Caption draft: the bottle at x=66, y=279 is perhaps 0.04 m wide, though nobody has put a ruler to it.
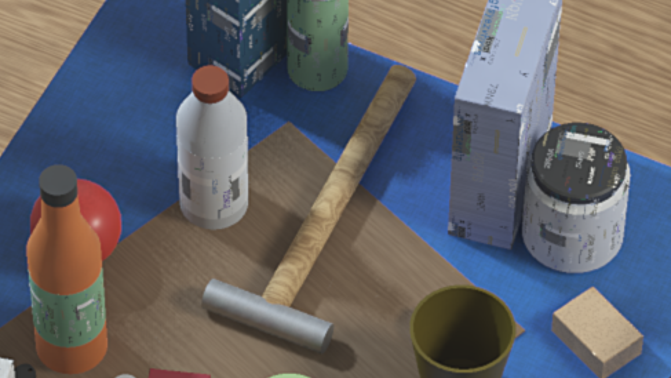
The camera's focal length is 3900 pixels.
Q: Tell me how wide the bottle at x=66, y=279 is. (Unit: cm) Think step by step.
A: Distance from the camera ≈ 314.6 cm
Endpoints: (30, 272), (101, 265)
Apparent size = √((101 - 30)² + (272 - 265)²) = 71 px
Physical size = distance from the camera · apparent size / focal length = 314.6 · 71 / 3900 = 5.7 cm
